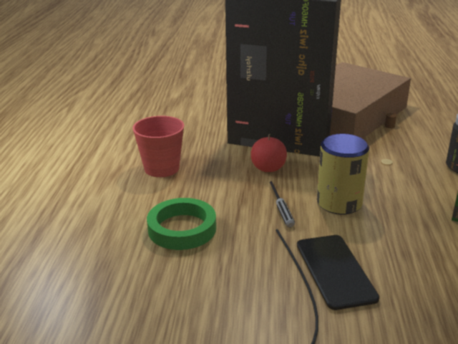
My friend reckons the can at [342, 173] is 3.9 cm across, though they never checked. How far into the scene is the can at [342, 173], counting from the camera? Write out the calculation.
True size ≈ 7.2 cm
Edge pixels: (318, 172), (365, 176)
Size in the image = sqrt((365 - 318)^2 + (176 - 172)^2) = 47 px
Focal length ≈ 580 px
Depth = focal length * true size / size in the image = 580 * 7.2 / 47 = 88.9 cm
